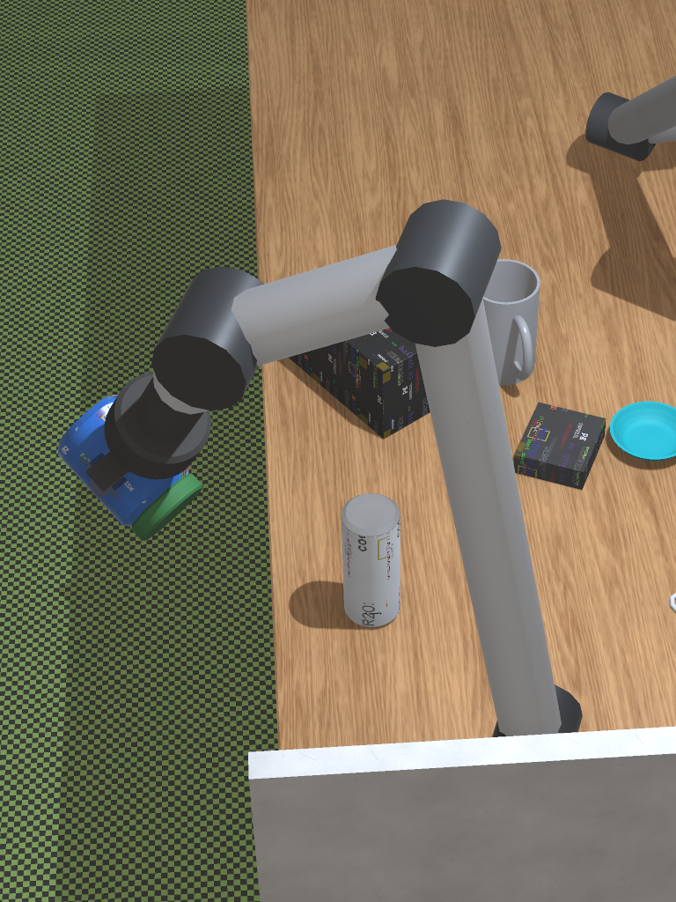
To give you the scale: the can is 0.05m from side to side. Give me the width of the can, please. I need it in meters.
0.05
